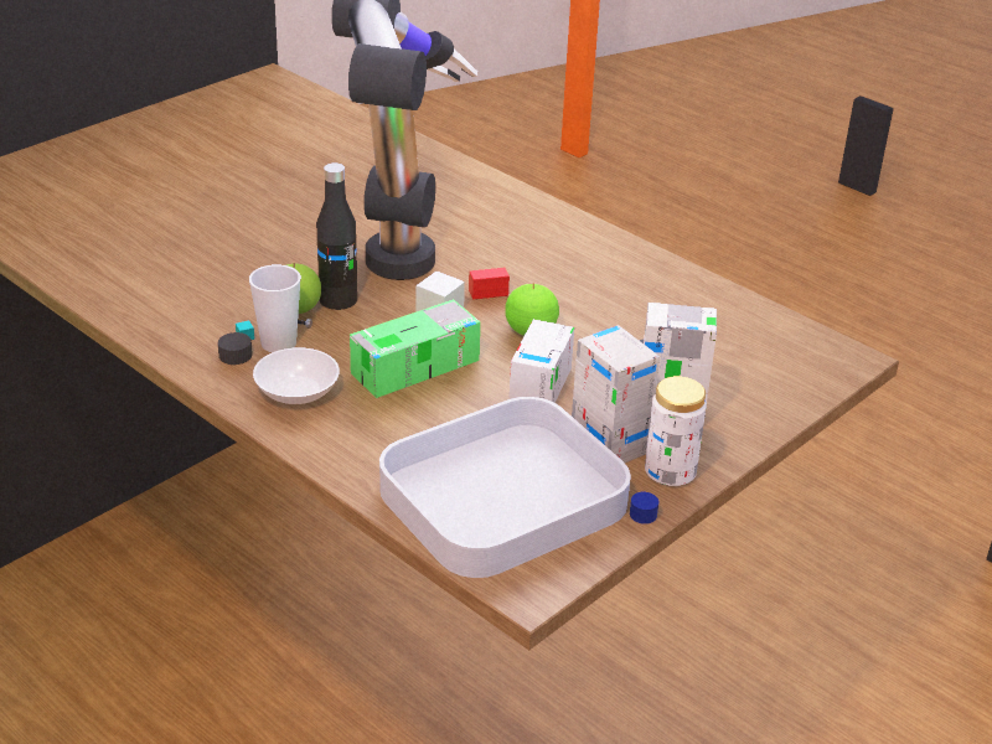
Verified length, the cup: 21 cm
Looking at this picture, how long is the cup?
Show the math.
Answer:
Real span = 21.0 cm, as given
So the length is 21.0 cm.
